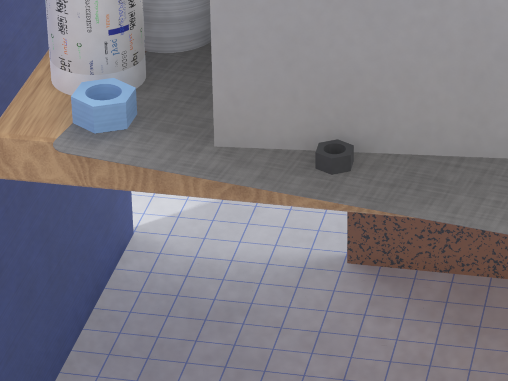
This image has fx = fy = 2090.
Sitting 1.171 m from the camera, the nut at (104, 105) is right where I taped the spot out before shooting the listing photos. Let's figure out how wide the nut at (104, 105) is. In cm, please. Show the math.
Depth = 117.1 cm (your figure)
Opposite edges: (71, 108), (136, 103)
Apparent size = sqrt((136 - 71)^2 + (108 - 103)^2) = 65 px
True size = depth * apparent size / focal length = 117.1 * 65 / 2090 = 3.6 cm
